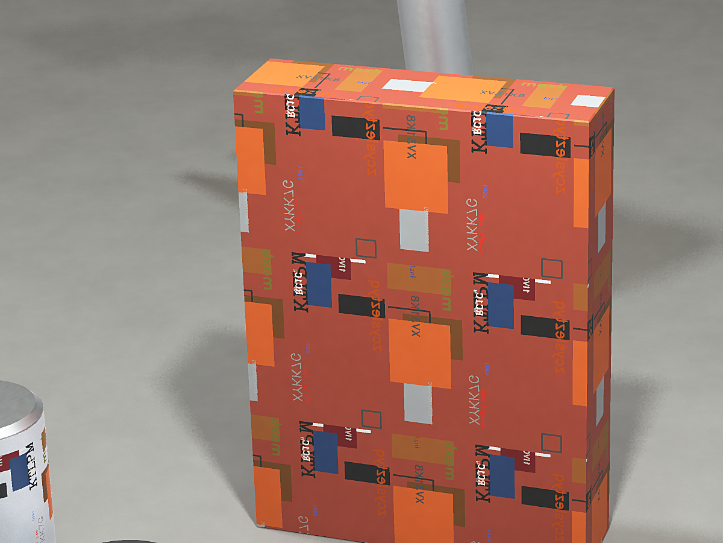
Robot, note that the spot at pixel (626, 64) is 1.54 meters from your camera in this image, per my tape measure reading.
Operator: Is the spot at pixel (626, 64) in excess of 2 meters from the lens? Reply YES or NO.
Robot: NO
